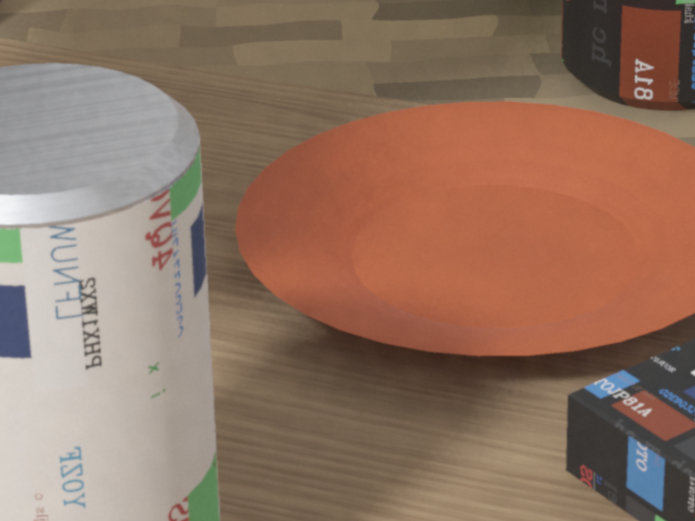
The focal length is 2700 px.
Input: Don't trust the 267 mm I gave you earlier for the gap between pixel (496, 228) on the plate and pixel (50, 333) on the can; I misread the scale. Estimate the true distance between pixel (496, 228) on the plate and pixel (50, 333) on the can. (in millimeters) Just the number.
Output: 237
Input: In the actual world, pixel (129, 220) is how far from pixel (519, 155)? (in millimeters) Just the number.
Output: 263
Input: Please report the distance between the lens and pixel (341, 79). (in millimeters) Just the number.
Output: 835
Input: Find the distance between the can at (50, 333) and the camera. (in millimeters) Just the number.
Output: 528
